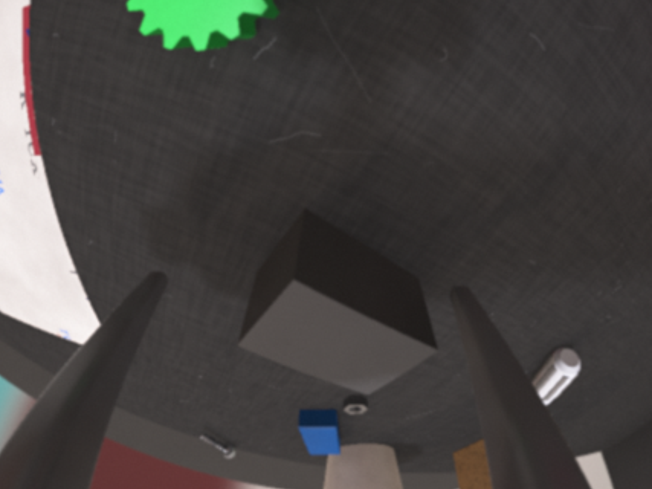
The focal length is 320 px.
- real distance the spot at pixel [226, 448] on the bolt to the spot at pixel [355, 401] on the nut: 14.9 cm
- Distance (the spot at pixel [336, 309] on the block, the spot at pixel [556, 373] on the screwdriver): 15.6 cm
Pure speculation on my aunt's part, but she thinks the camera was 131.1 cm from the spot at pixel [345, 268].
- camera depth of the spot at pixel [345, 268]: 9.2 cm
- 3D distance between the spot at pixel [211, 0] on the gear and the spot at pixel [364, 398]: 19.4 cm
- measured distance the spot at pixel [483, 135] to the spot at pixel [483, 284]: 6.4 cm
